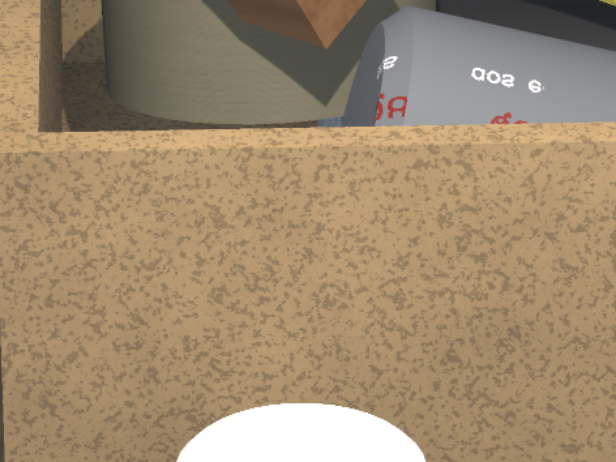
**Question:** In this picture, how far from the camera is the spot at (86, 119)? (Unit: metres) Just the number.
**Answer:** 1.69

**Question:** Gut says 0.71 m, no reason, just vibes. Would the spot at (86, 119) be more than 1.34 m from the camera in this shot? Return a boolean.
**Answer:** true

